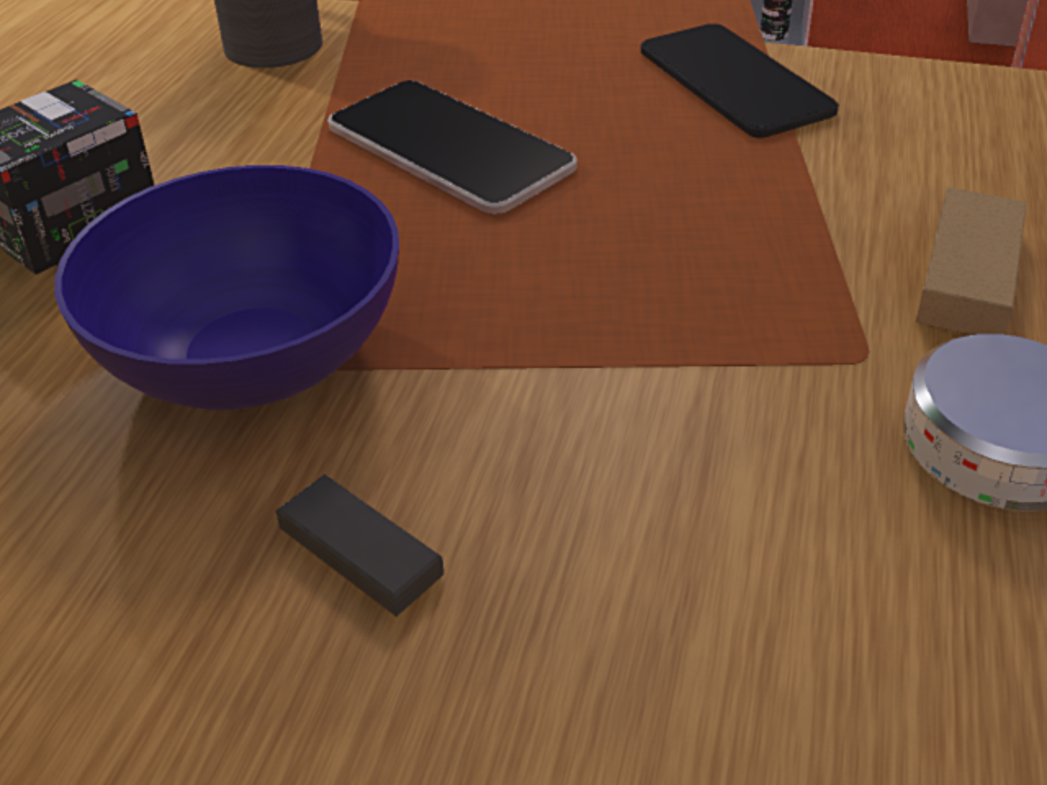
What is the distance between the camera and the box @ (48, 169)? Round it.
Roughly 0.63 meters from the viewpoint.

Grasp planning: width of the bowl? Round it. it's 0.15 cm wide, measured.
About 0.15 meters, going by the photo. Is 0.15 cm a typo?

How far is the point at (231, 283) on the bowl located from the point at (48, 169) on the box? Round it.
Estimated: 0.12 meters.

